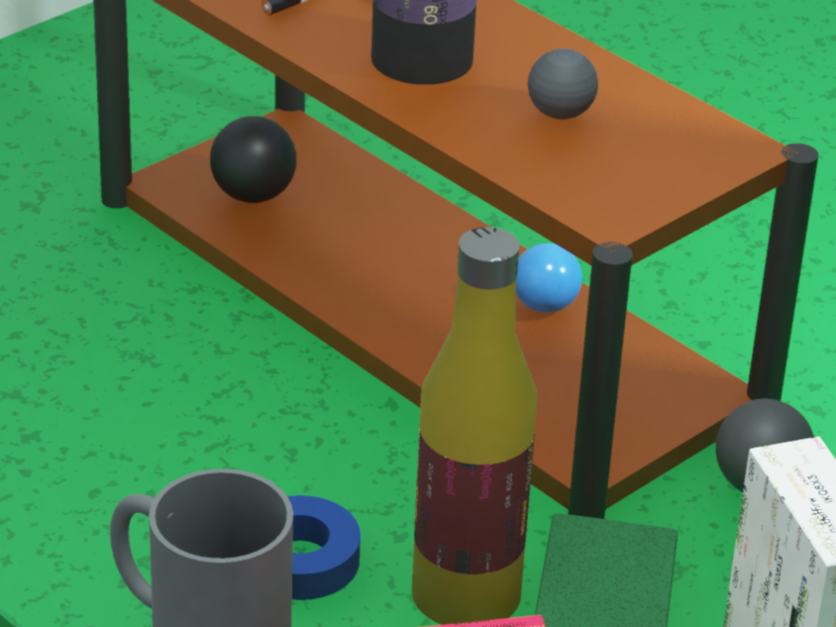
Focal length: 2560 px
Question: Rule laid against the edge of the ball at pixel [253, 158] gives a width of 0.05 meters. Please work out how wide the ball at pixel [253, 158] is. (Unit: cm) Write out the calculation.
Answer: True size = 5.0 cm (your figure)
There's nothing to calculate: the width is 5.0 cm.
